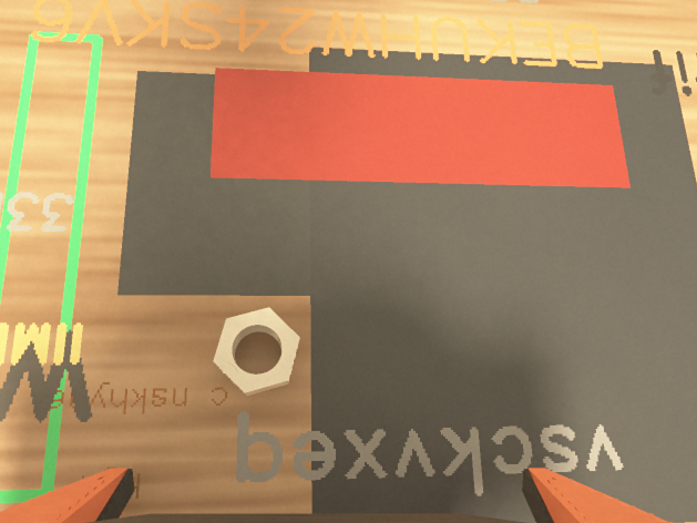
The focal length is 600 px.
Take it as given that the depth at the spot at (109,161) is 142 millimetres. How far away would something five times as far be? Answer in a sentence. Going by the figure you gave, it's 710 millimetres.
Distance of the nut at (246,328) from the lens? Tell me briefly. Depth: 127 millimetres.
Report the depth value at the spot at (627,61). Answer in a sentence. That's 168 millimetres.
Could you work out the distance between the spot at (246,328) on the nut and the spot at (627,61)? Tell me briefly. 129 millimetres
